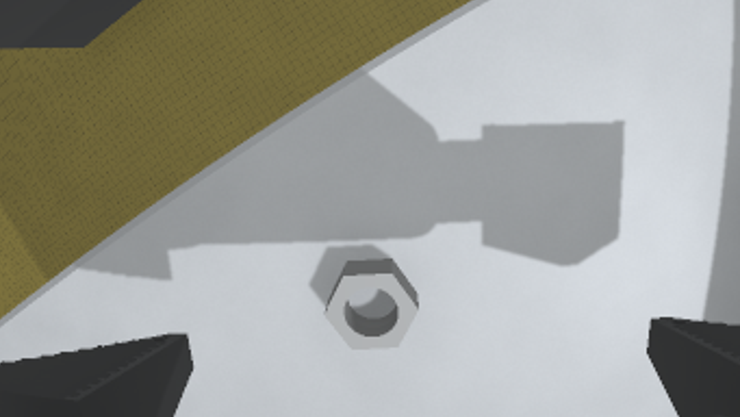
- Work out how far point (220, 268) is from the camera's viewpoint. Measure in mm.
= 145
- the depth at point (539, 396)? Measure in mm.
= 151
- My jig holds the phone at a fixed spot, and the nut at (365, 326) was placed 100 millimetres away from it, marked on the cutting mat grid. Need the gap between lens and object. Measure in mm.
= 100
